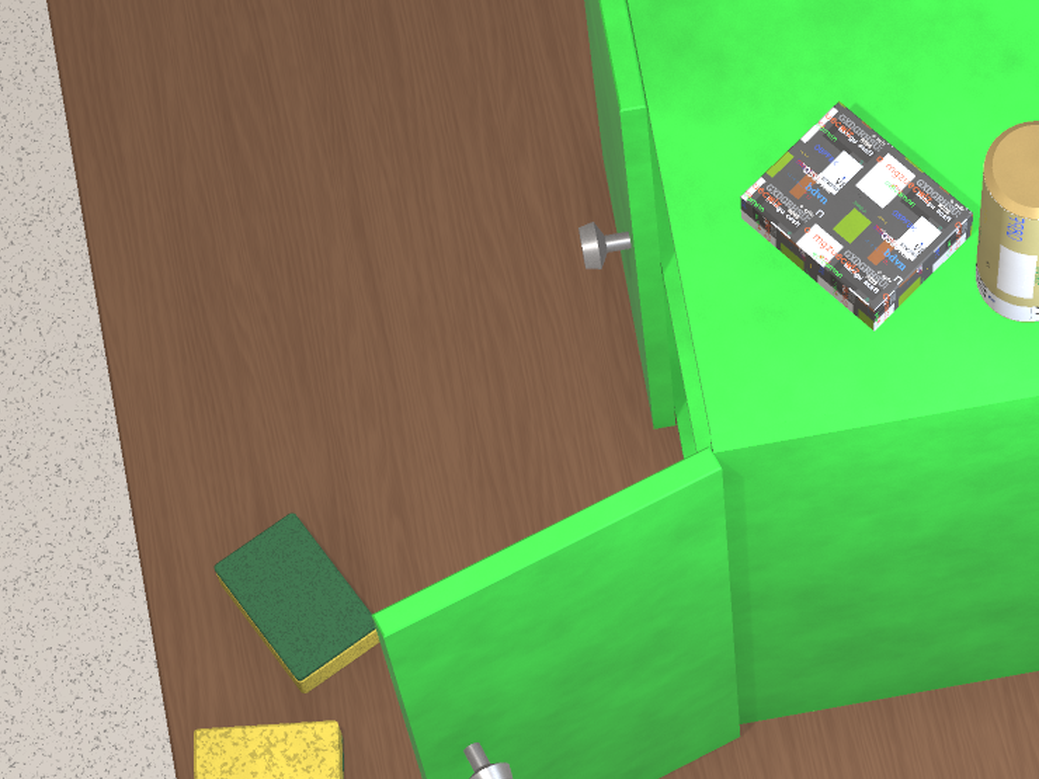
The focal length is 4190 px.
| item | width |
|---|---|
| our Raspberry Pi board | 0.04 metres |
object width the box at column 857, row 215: 0.1 metres.
